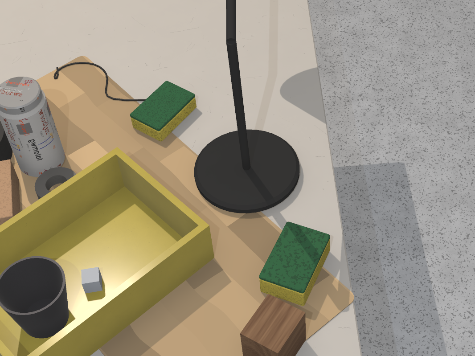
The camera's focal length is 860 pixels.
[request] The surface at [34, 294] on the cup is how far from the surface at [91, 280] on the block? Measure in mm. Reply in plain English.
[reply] ~77 millimeters
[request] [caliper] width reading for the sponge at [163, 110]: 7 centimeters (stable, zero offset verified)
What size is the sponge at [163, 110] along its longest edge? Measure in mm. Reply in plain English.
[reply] 102 millimeters.
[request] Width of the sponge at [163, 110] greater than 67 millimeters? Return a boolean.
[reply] True
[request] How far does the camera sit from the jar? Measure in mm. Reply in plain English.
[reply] The camera is 1275 millimeters from the jar.
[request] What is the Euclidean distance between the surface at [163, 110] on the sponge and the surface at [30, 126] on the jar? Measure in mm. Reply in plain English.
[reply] Straight line: 226 millimeters.
